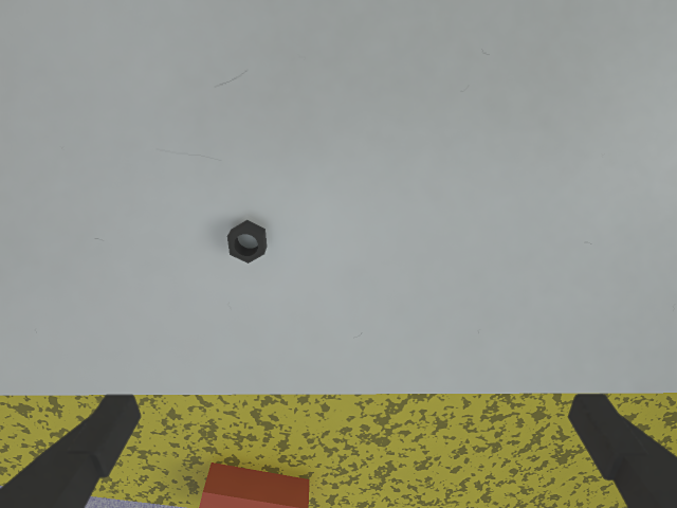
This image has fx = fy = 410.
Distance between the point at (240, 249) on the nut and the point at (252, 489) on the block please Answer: 16 centimeters
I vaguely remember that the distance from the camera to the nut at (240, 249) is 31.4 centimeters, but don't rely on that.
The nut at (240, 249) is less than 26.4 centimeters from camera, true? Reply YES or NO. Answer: YES
